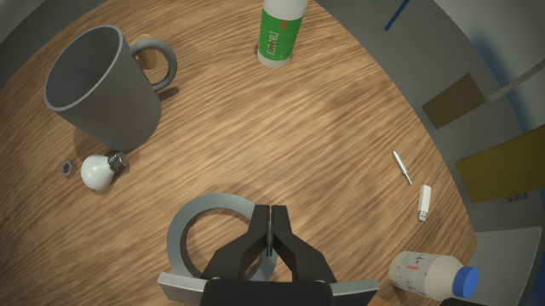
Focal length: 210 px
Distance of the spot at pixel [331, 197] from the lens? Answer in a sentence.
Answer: The spot at pixel [331, 197] sits 22 cm from the camera.
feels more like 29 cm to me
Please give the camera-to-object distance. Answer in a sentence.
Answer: The camera sees the spot at pixel [331, 197] at a depth of 22 cm.
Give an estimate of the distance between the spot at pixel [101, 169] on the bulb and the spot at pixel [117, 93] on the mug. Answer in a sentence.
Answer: The distance from the spot at pixel [101, 169] on the bulb to the spot at pixel [117, 93] on the mug is 9 cm.
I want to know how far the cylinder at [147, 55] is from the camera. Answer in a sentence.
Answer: Relative to the camera, the cylinder at [147, 55] sits at a depth of 22 cm.
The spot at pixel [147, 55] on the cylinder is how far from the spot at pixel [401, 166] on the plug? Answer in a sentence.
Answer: The 3D distance between the spot at pixel [401, 166] on the plug and the spot at pixel [147, 55] on the cylinder comes to 35 cm.
